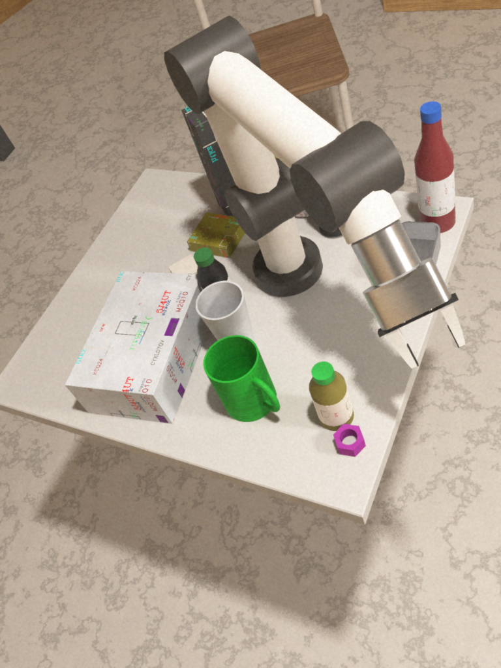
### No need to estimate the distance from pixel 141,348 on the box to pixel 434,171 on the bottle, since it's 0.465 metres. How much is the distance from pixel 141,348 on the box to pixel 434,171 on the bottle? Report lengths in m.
0.465 metres

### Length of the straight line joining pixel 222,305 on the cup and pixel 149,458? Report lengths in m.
Roughly 0.872 metres

